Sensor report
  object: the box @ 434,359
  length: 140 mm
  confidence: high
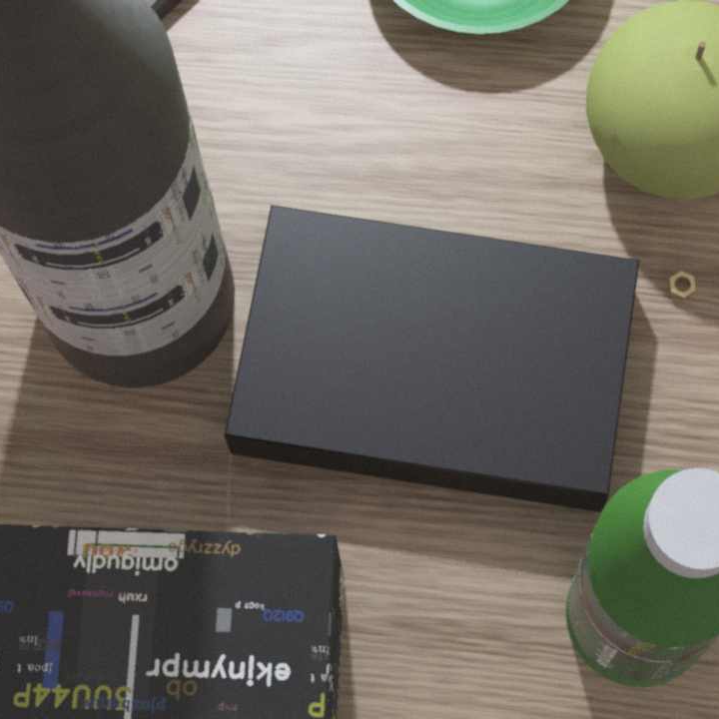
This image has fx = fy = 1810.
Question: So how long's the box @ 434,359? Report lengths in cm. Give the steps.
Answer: Actual span: about 14.0 cm (from the question)
So the length is 14.0 cm.
